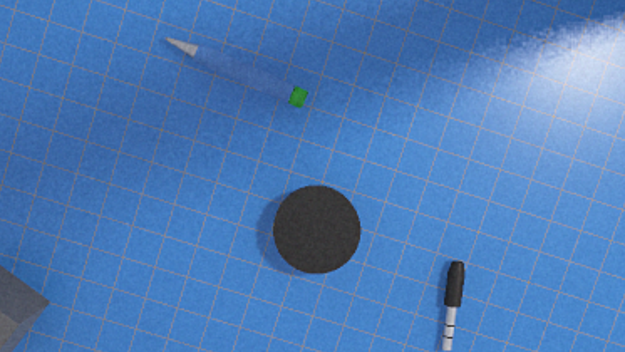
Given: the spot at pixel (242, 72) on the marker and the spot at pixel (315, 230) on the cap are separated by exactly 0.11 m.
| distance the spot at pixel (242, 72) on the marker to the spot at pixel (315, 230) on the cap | 0.11 m |
